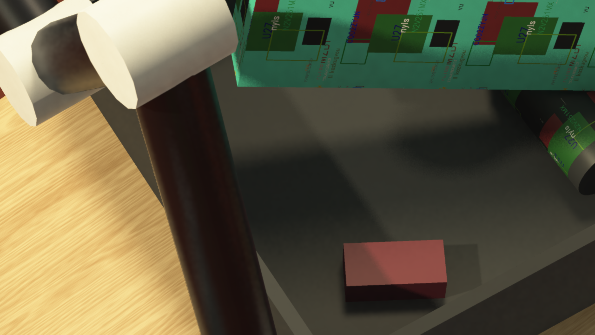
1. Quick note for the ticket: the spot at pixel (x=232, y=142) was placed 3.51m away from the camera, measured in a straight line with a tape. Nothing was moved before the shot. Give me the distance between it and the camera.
3.51m
